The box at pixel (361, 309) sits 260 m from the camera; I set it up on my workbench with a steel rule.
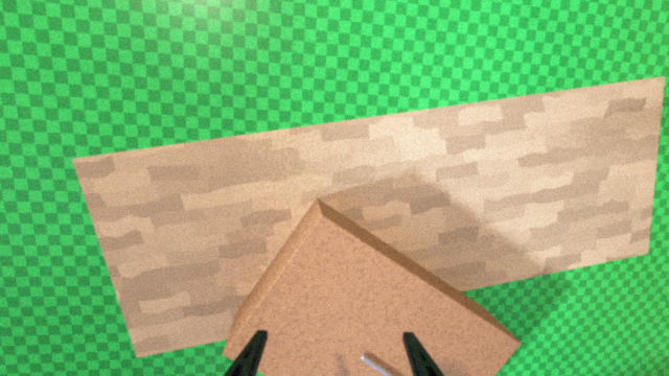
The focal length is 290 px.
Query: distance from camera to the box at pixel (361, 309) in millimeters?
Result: I think there's been a mix-up: it looks like 260 millimeters, not 260 m.
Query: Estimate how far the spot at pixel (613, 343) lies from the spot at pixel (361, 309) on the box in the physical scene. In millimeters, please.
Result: ~377 millimeters
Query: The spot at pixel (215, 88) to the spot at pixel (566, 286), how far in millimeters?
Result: ~452 millimeters
